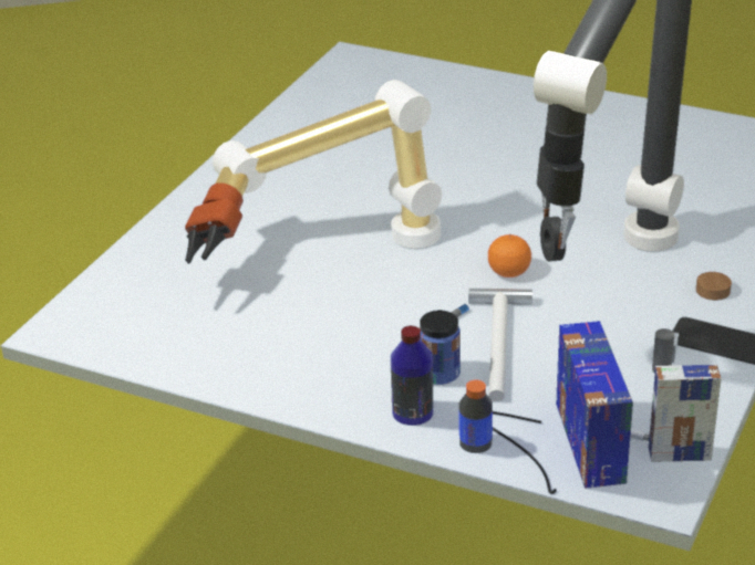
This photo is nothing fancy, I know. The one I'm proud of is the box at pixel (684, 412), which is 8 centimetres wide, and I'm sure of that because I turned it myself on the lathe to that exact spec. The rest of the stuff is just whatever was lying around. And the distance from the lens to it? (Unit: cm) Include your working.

True size ≈ 8.0 cm (given)
Edges: (651, 410), (716, 416)
Size in the image = √((716 − 651)² + (416 − 410)²) = 65 px
Focal length ≈ 1540 px
Depth = focal length × true size / size in the image = 1540 × 8.0 / 65 = 189.5 cm
